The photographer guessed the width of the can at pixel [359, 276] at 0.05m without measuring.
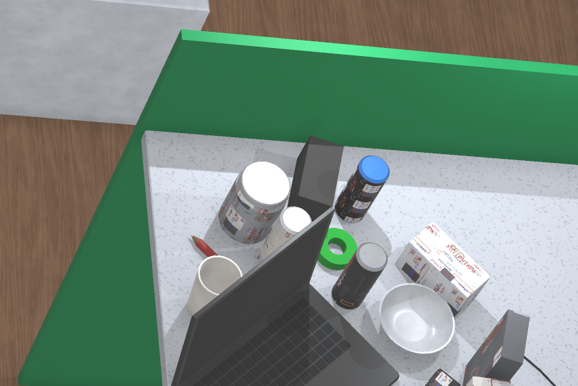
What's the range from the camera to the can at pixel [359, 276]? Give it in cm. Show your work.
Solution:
Real size ≈ 5.2 cm
Edges: (346, 267), (373, 284)
Size in pixels = √((373 - 346)² + (284 - 267)²) = 32 px
Focal length ≈ 2810 px
Depth = focal length × real size / size in pixels = 2810 × 5.2 / 32 = 456.6 cm
